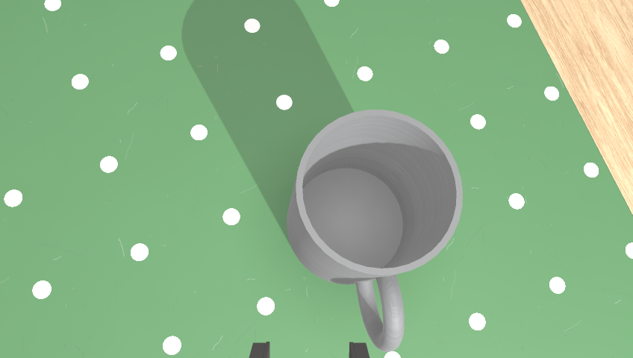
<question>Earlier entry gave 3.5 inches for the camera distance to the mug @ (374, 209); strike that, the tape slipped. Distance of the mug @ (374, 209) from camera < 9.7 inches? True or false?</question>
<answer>false</answer>
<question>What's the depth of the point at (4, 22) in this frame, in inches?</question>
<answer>14.3</answer>
